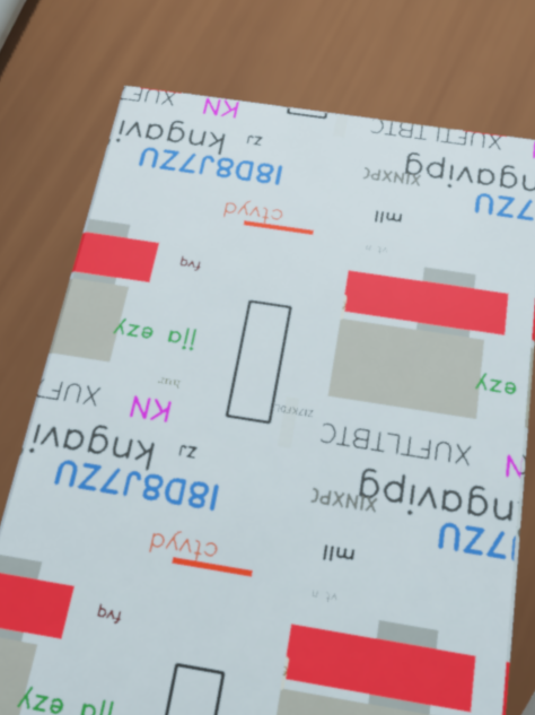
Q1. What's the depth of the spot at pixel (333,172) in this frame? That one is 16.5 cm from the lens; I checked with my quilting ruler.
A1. 16.5 cm.

